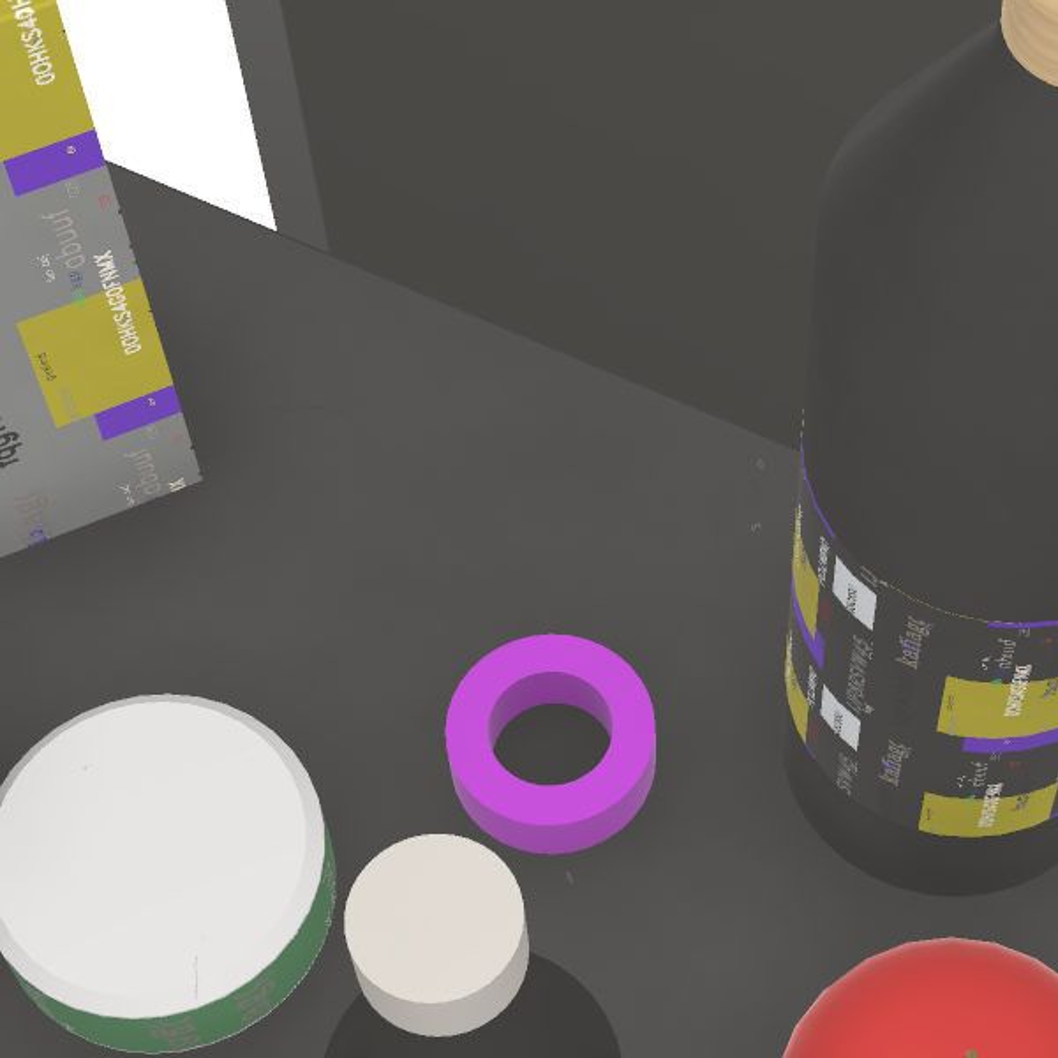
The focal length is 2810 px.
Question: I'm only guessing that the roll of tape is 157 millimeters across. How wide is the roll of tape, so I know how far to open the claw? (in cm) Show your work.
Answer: Depth ~ 71.7 cm
Edges: (447, 744), (655, 744)
Apparent size = 655 - 447 = 208 px
True size = depth * apparent size / focal length = 71.7 * 208 / 2810 = 5.3 cm
